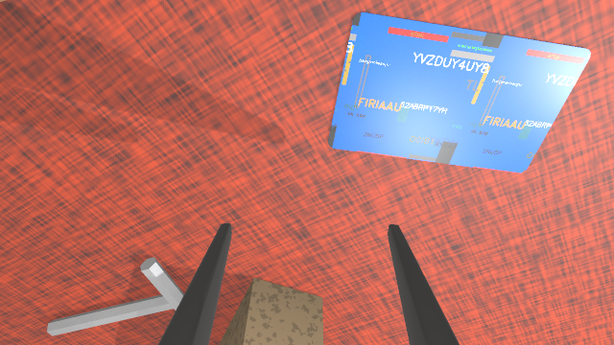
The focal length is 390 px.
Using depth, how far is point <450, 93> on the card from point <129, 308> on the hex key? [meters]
0.198
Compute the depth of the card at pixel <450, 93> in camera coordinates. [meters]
0.147
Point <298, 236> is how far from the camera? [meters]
0.191
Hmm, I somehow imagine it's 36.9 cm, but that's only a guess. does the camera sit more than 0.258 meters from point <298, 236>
No.
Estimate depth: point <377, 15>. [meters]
0.131
